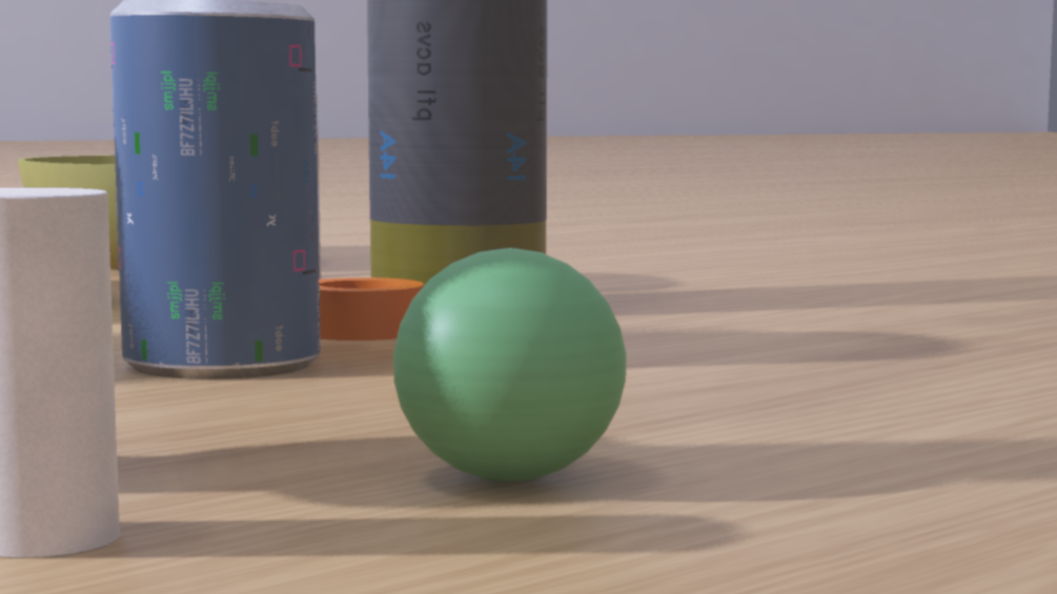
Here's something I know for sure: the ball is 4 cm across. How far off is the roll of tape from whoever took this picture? Approx. 49 cm
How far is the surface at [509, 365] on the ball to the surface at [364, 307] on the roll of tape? Approx. 20.5 cm
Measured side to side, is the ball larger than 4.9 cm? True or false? False
